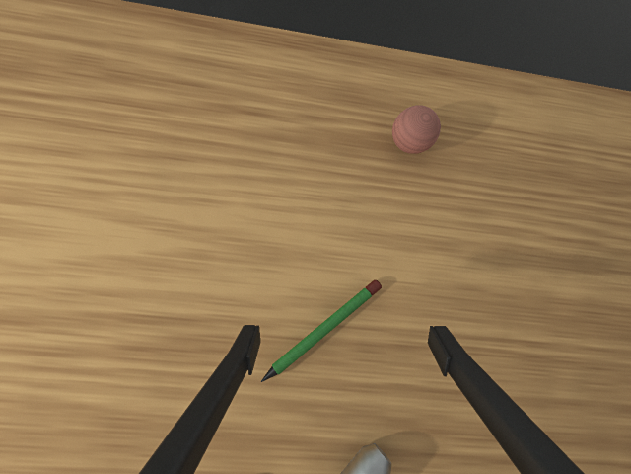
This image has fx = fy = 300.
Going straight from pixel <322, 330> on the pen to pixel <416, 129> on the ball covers 15.4 cm.
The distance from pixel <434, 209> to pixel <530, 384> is 14.6 cm.
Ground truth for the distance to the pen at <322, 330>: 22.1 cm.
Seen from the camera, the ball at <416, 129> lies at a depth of 23 cm.
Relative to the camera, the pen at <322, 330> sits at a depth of 22.1 cm.
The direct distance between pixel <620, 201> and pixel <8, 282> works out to 50.3 cm.
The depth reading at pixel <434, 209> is 25.7 cm.
